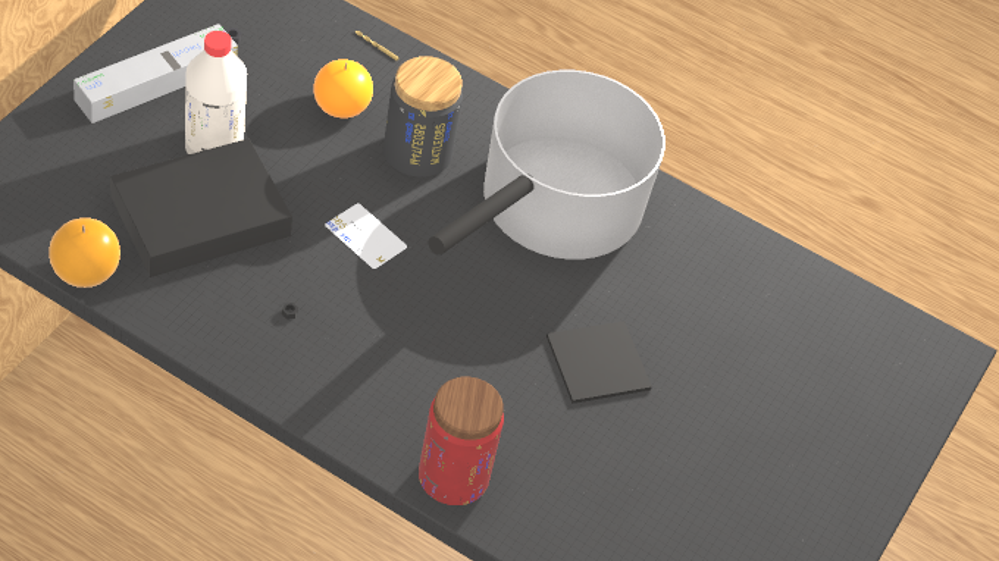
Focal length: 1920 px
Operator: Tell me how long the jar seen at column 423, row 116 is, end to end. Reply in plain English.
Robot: Around 0.14 meters, longest side.
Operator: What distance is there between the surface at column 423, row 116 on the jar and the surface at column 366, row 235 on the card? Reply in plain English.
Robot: My estimate is 0.15 meters.
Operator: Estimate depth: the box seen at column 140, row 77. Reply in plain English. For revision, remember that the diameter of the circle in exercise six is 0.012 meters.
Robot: Looks like 2.29 meters.
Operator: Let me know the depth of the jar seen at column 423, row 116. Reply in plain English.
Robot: I'd say 2.21 meters.
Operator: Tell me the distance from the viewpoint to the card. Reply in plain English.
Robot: 2.22 meters from the camera.
